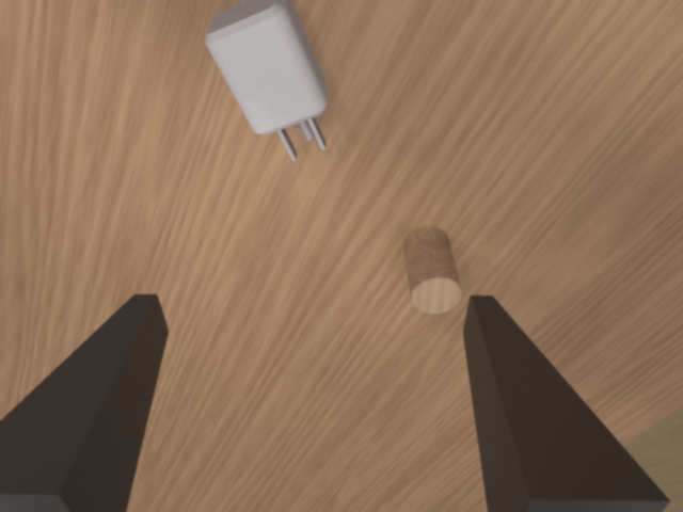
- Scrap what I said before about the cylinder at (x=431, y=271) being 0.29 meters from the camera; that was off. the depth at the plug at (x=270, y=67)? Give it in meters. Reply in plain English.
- Roughly 0.197 meters.
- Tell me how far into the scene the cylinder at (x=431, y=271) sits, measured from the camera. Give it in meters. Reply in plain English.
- About 0.253 meters from the camera.
